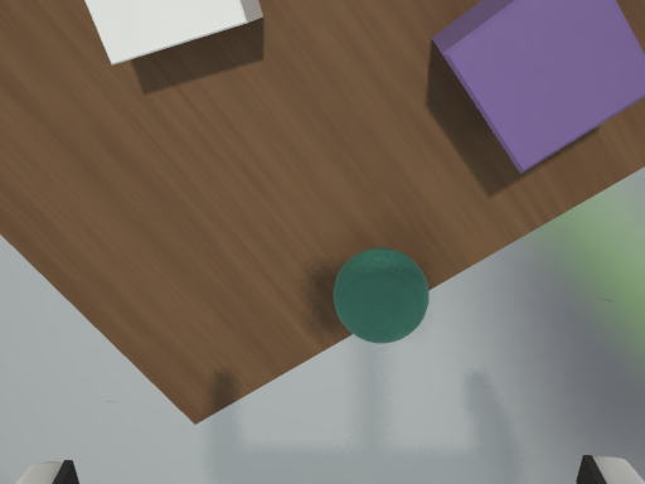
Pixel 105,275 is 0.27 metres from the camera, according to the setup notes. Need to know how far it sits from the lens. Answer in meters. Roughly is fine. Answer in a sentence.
The camera is 0.27 metres from pixel 105,275.
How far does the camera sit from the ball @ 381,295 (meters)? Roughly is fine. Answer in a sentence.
It's 0.22 metres away.
